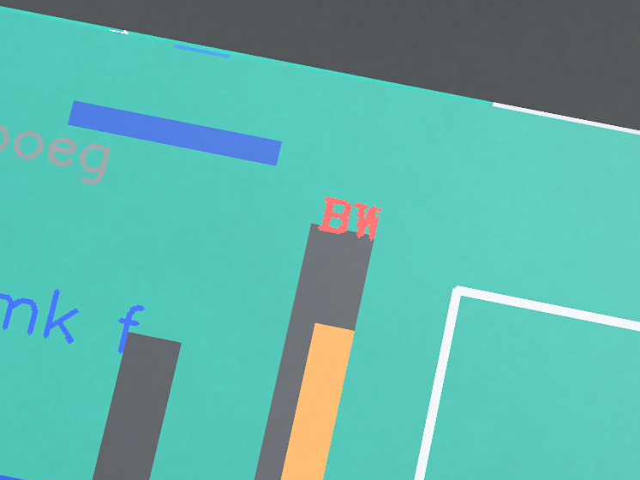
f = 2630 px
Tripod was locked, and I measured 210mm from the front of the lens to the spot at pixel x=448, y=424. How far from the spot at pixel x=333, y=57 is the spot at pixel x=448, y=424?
roughly 244mm
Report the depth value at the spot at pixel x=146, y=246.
roughly 215mm
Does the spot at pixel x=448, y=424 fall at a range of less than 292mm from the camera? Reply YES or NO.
YES
